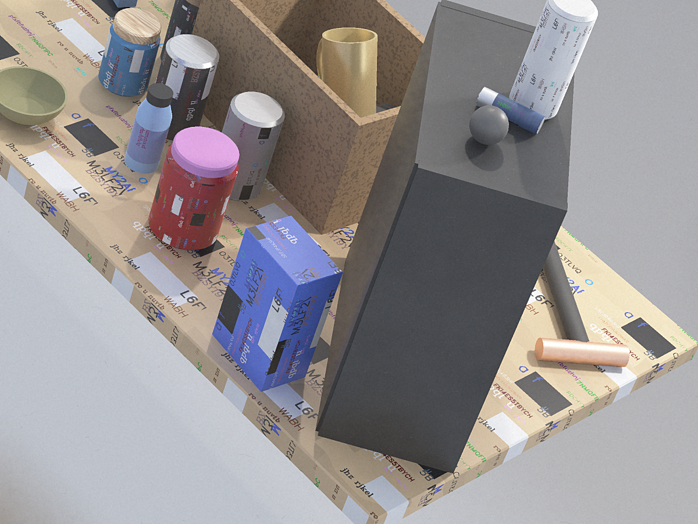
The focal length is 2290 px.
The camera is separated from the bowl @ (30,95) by 9.2 feet.
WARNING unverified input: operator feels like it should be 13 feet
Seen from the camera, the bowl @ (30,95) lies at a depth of 9.2 feet.
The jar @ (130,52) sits 9.2 feet from the camera.
